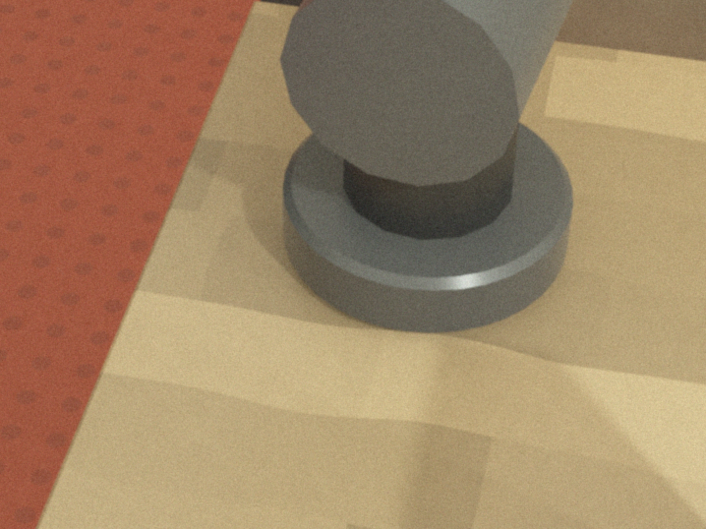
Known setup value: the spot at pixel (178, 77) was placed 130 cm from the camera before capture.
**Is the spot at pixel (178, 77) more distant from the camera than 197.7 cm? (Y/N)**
N

